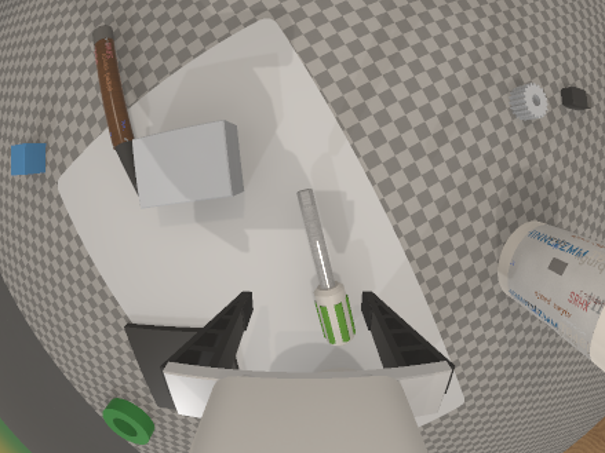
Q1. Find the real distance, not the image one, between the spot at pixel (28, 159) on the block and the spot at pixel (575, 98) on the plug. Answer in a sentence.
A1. It comes to 461 millimetres.

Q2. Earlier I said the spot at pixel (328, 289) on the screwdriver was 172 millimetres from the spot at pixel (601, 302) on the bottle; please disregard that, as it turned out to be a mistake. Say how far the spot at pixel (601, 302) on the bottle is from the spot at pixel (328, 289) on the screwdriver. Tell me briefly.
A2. Roughly 167 millimetres in a straight line.

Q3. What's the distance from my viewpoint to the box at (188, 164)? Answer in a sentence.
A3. The camera is 154 millimetres from the box at (188, 164).

